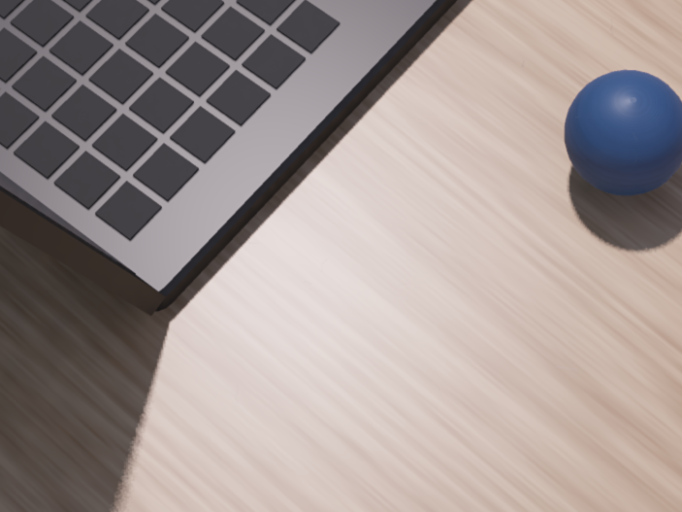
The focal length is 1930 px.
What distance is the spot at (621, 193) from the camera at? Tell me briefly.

The z-distance from the camera to the spot at (621, 193) is 651 mm.

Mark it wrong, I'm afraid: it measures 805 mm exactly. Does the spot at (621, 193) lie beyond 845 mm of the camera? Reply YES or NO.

NO.

